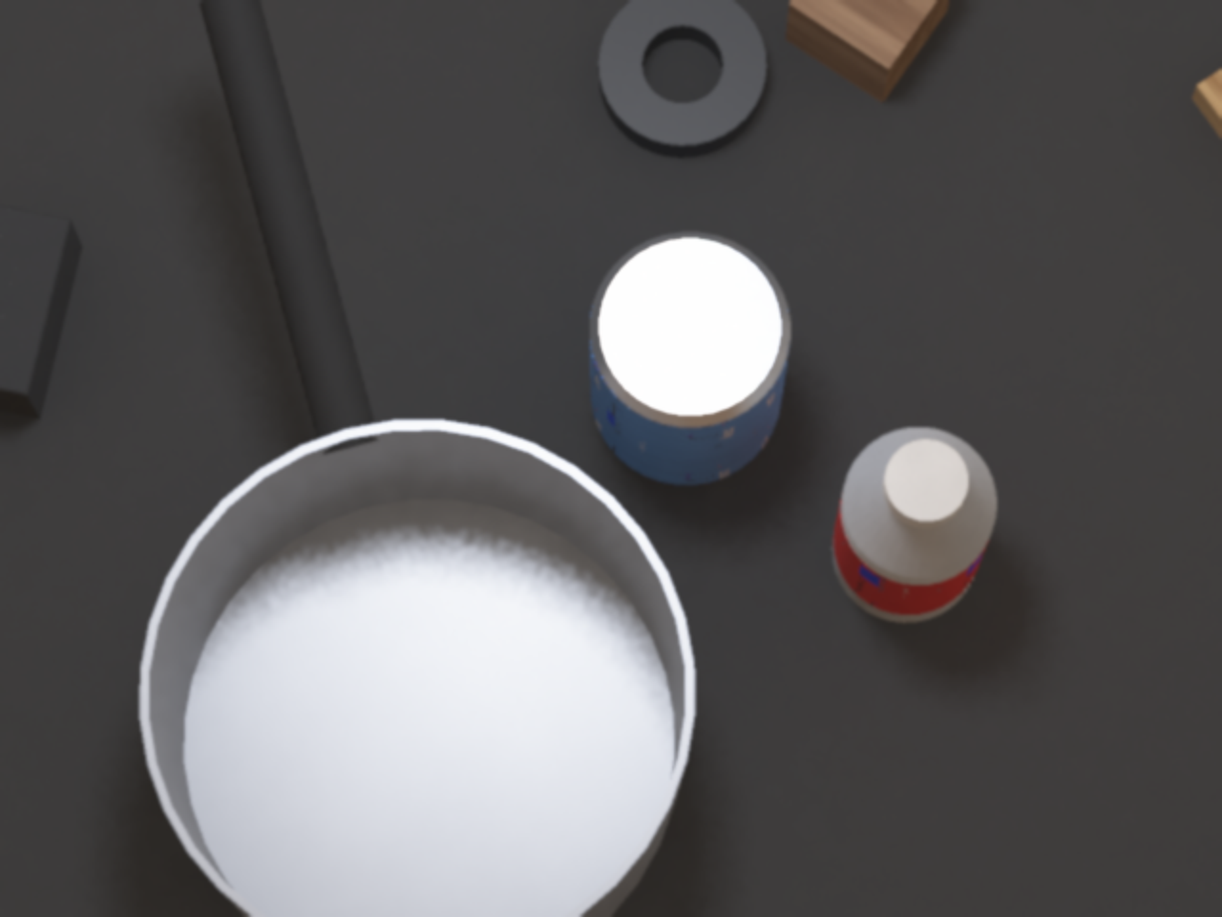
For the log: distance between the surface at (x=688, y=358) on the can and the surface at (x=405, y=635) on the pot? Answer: 0.6 feet
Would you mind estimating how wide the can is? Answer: 0.2 feet
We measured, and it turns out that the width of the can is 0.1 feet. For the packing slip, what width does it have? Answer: 0.1 feet
